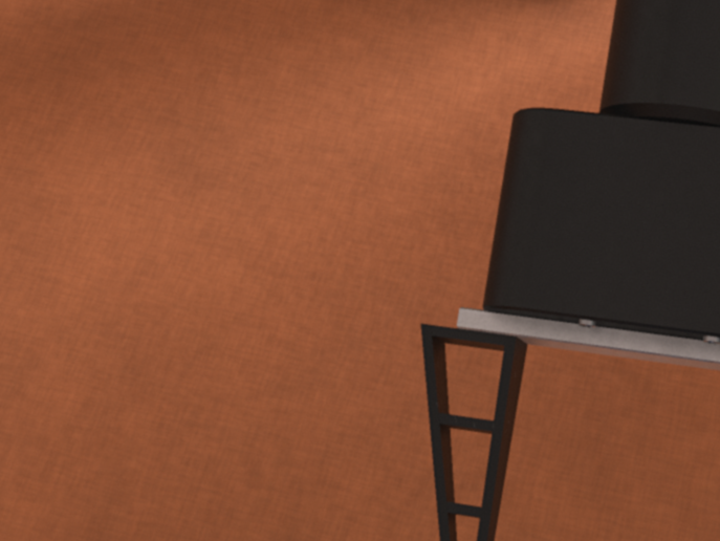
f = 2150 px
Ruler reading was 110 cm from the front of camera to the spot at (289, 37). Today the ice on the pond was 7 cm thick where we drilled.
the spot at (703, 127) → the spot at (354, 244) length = 42 cm.
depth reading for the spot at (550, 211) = 63 cm.
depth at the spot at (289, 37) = 110 cm.
